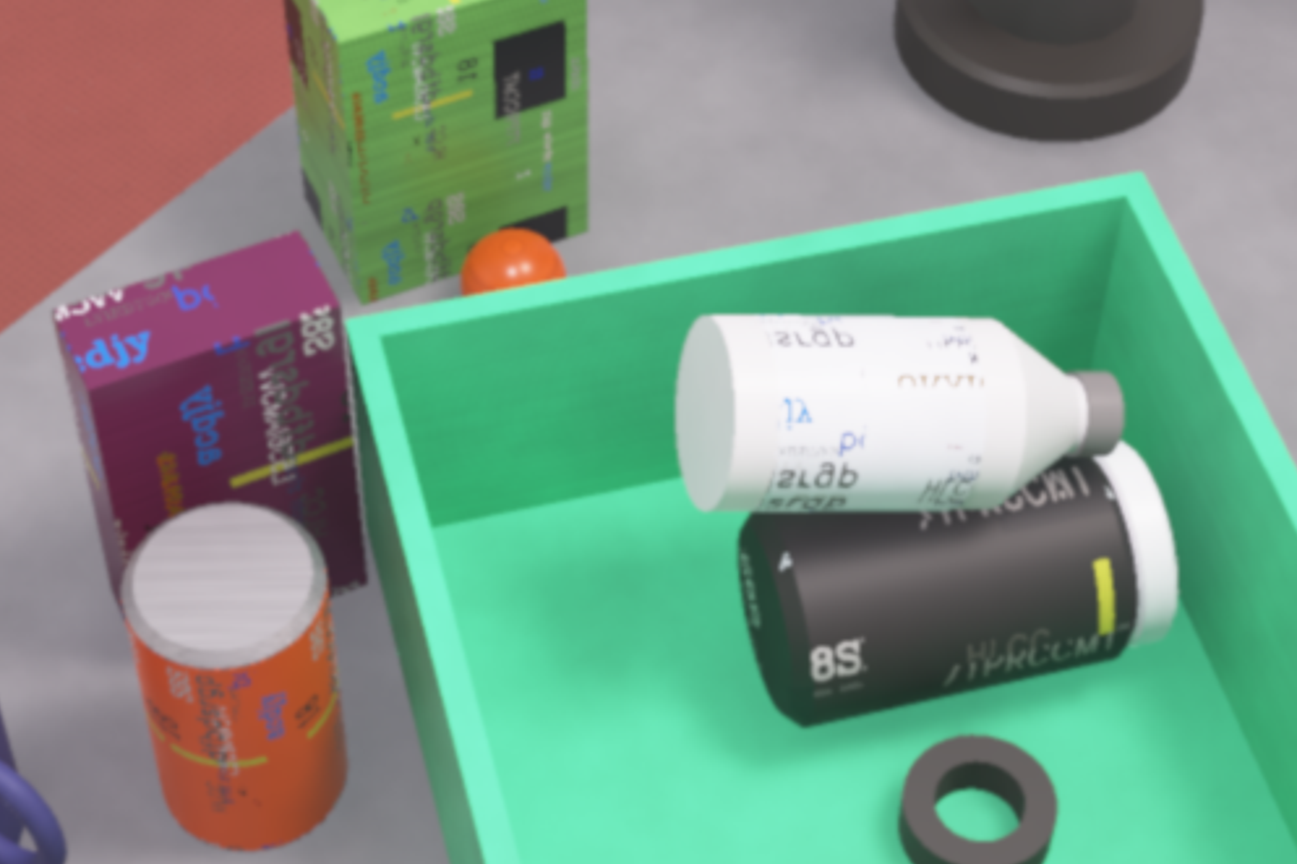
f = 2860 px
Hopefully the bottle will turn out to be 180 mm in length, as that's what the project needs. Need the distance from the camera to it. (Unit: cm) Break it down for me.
Real span ≈ 15.5 cm
Edge pixels: (677, 413), (1123, 413)
Span in the image = 1123 - 677 = 446 px
Distance from the camera = focal length × real span / span in the image = 2860 × 15.5 / 446 = 99.4 cm
